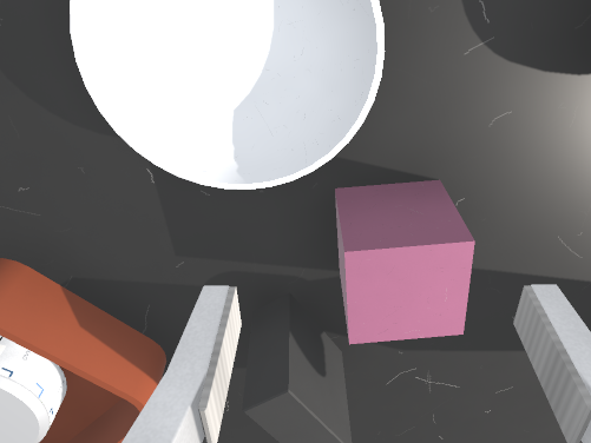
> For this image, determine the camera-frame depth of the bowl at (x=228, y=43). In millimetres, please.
214
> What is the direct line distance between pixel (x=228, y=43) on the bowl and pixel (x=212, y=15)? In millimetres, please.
13
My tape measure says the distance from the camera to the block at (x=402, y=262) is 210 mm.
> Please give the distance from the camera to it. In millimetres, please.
210
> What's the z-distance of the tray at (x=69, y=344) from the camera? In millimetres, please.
272
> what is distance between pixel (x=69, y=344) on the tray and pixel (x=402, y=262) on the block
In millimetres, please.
191
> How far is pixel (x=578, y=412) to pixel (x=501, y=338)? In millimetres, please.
248
